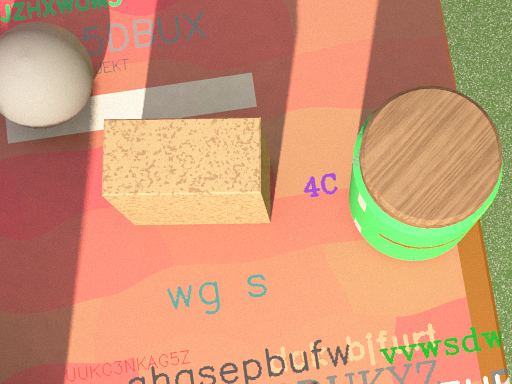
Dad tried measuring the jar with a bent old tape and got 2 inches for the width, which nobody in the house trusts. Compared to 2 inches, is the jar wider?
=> Yes
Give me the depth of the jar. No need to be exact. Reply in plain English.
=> Along the camera's viewing axis, the jar is 20 inches out.
